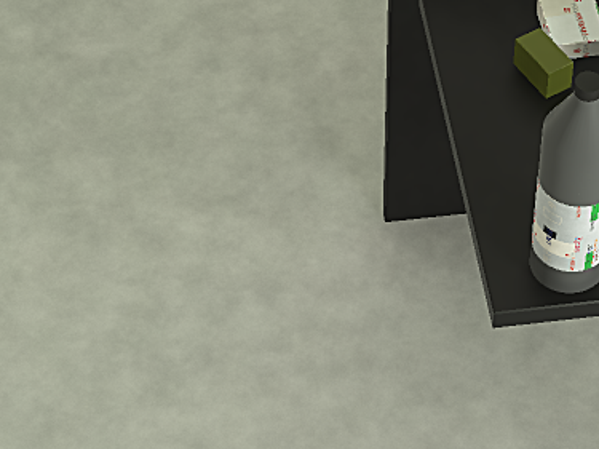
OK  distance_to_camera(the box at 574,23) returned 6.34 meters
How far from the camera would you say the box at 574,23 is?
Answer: It's 6.34 meters away.
